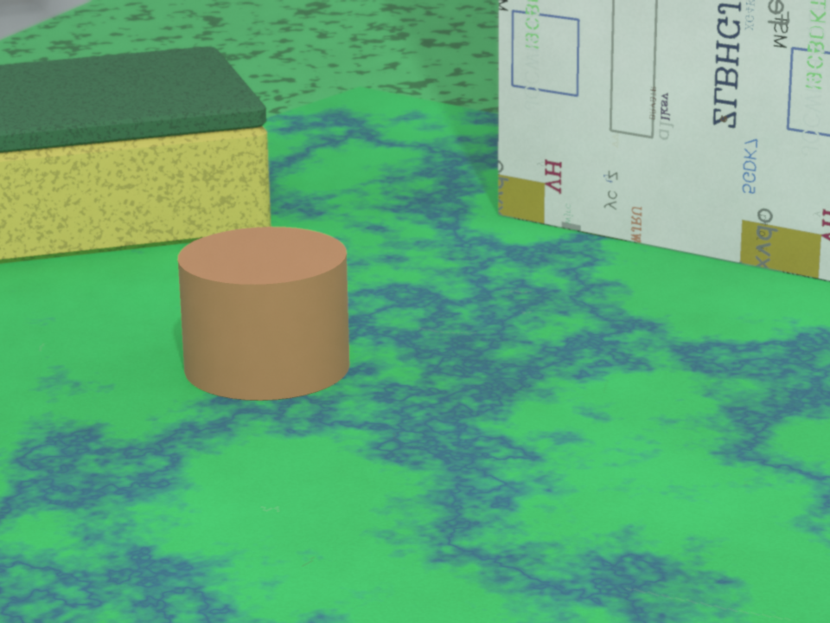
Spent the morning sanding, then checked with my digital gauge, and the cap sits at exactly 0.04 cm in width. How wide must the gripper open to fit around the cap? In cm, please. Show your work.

0.04 cm can't be right, so I'll go by the picture.
Depth ≈ 46.3 cm
Edge pixels: (182, 317), (347, 310)
Apparent size = √((347 − 182)² + (317 − 310)²) = 165 px
Focal length ≈ 2050 px
Real size = depth × apparent size / focal length = 46.3 × 165 / 2050 = 3.7 cm
